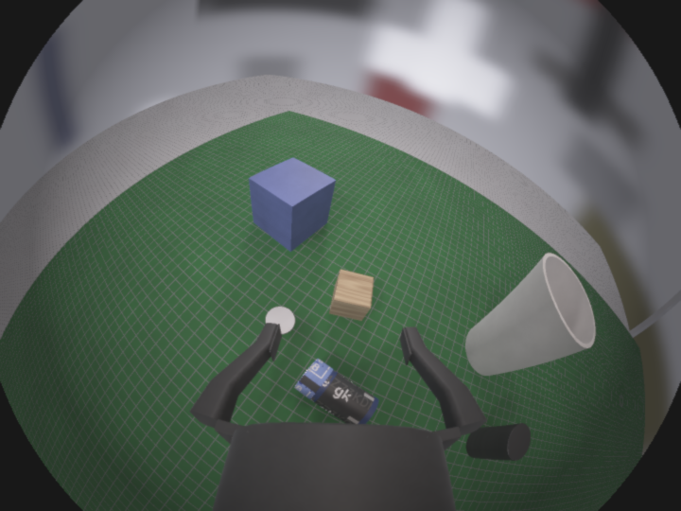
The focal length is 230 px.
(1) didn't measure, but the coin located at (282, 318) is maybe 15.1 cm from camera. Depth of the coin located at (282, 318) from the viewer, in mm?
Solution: It's about 166 mm away.
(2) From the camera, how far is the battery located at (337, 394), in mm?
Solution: Somewhere near 118 mm.
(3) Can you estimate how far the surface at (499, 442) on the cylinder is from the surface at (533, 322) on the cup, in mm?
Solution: That's roughly 90 mm.
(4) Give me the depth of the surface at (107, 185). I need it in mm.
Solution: I'd estimate 1074 mm.
